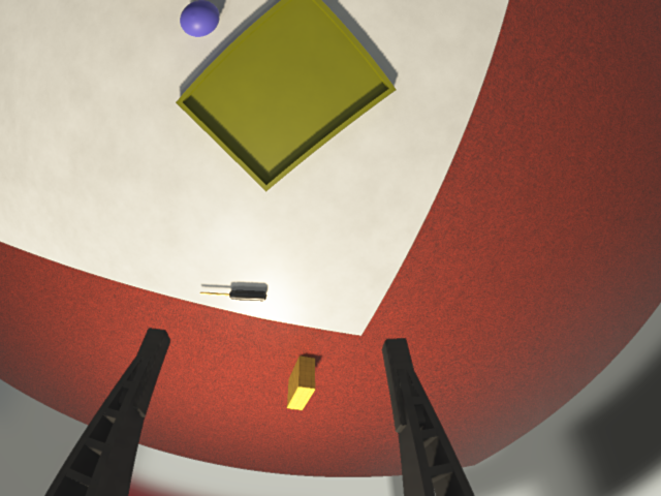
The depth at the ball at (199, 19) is 217 millimeters.
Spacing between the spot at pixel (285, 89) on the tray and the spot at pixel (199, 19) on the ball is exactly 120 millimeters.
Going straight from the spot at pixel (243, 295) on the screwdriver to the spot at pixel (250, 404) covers 2028 millimeters.
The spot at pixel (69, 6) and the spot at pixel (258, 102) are 302 millimeters apart.
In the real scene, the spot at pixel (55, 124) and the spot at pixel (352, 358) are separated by 1776 millimeters, point to point.
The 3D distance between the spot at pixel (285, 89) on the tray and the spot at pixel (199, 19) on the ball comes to 120 millimeters.
